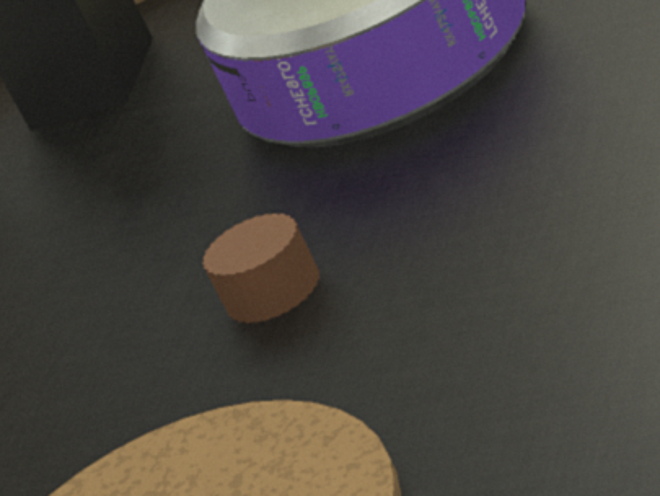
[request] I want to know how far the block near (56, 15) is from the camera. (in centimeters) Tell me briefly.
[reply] Looks like 66 centimetres.
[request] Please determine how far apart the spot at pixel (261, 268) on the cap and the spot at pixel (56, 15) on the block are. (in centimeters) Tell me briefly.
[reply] I get 16 centimetres.
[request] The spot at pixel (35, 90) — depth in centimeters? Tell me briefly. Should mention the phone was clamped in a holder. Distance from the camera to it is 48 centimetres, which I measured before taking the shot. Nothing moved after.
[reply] The camera is 48 centimetres from the spot at pixel (35, 90).
